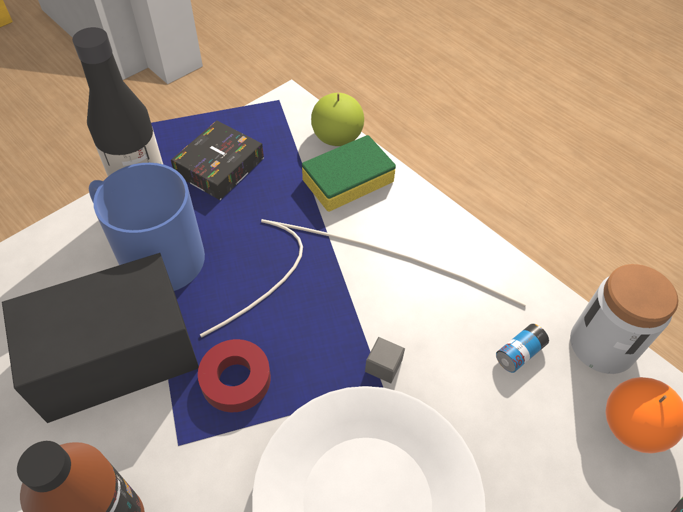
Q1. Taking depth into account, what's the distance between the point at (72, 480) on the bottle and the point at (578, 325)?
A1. 0.47 m

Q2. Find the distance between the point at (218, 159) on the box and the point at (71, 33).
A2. 1.48 m

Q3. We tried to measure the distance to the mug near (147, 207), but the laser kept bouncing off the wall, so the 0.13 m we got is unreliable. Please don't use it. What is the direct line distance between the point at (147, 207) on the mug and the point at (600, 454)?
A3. 0.52 m

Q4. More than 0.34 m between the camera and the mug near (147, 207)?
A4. yes

